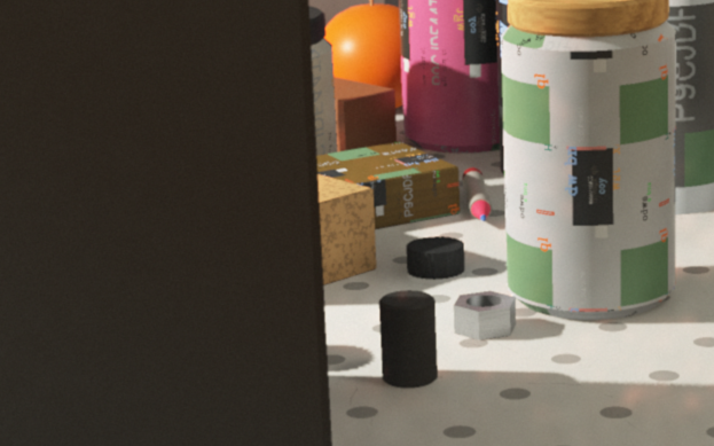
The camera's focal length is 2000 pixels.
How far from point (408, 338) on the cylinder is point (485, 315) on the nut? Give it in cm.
That's roughly 6.8 centimeters.
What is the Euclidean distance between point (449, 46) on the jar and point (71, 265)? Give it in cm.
Roughly 64.9 centimeters.
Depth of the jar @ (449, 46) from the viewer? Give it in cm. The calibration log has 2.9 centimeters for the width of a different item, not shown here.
That's 118.8 centimeters.
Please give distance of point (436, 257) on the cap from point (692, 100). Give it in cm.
Approximately 17.5 centimeters.
